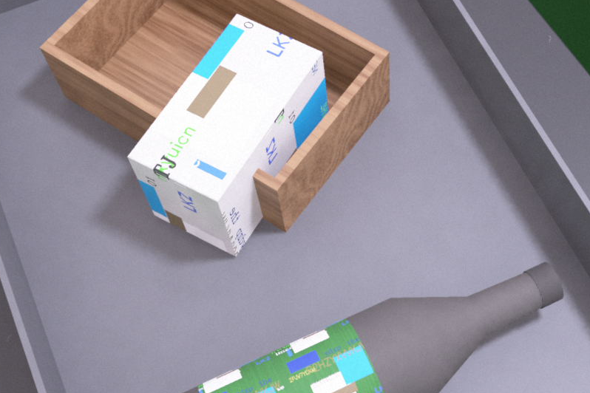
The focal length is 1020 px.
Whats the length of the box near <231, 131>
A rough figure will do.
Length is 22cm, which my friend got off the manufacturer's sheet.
22cm
